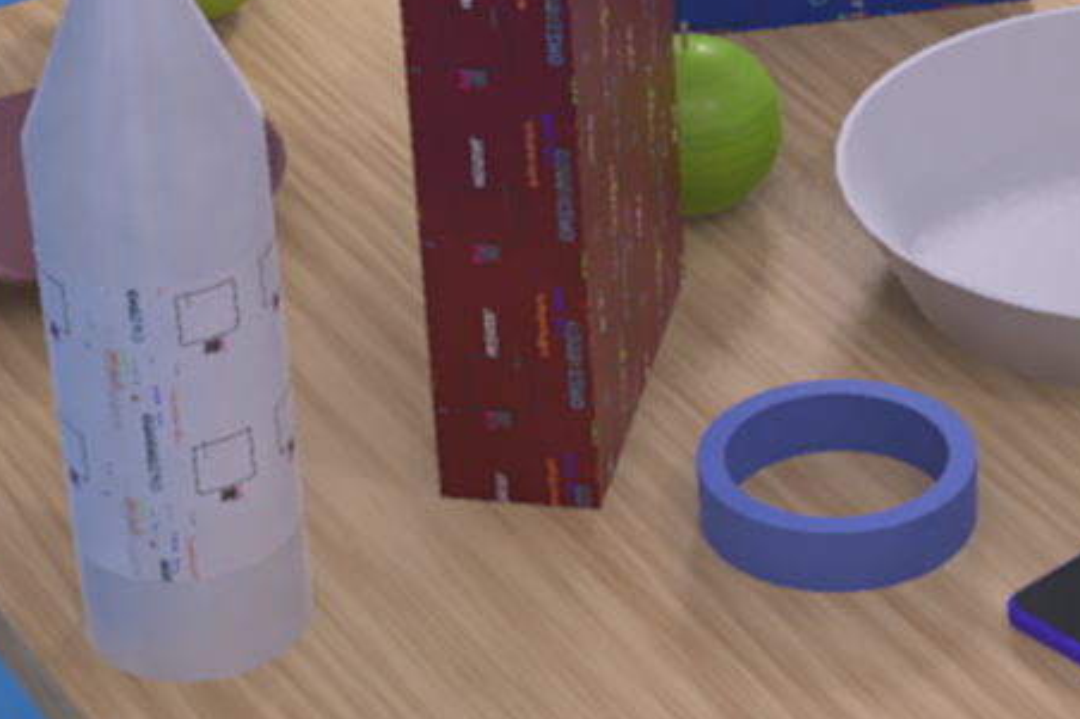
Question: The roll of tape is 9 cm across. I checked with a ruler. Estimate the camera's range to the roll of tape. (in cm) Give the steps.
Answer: Physical size = 9.0 cm (as stated)
Edge pixels: (698, 486), (976, 486)
Size in the image = 976 - 698 = 278 px
Focal length: about 4300 px
Depth = focal length * physical size / size in the image = 4300 * 9.0 / 278 = 139.2 cm
